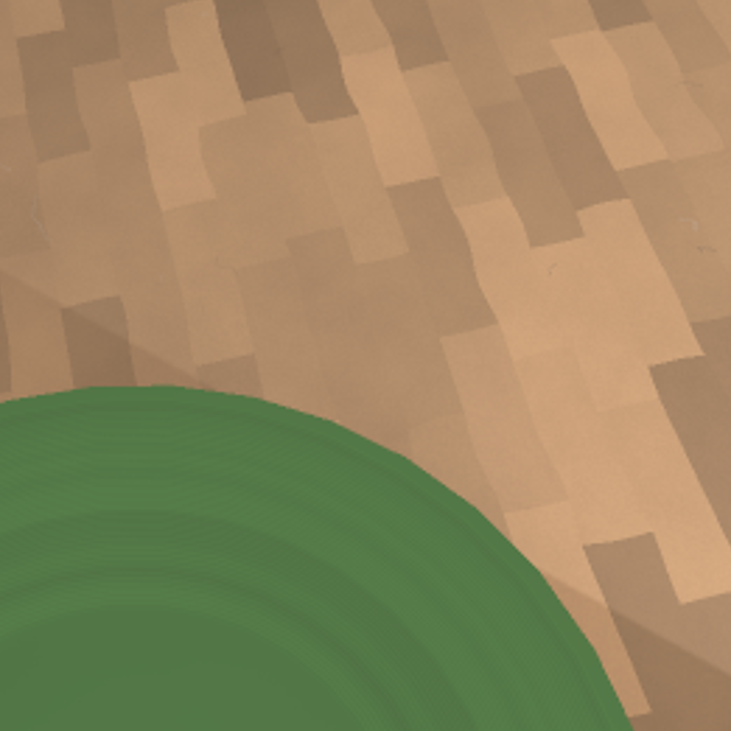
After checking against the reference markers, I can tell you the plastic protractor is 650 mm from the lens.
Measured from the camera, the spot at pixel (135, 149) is 268 mm away.
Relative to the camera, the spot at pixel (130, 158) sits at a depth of 266 mm.
